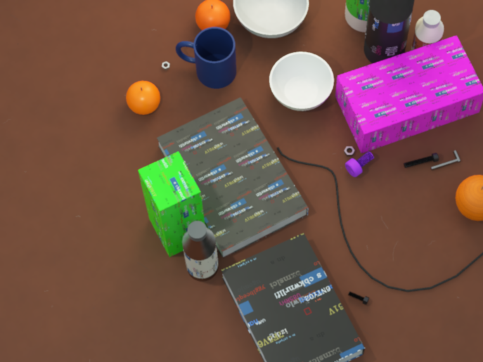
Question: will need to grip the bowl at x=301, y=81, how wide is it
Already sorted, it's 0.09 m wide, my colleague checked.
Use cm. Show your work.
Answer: True size ≈ 9.0 cm, as given
No estimate is needed, so the answer is 9.0 cm.
